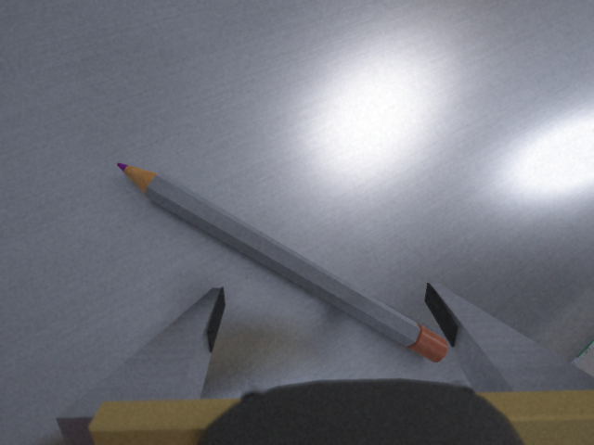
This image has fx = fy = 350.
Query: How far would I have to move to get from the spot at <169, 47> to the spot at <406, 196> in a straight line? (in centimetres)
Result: about 12.5 cm
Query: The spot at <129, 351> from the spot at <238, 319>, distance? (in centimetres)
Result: about 3.9 cm
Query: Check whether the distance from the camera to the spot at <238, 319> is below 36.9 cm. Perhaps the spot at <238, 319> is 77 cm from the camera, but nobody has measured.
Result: yes
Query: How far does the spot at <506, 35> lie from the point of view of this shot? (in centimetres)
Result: about 20.6 cm
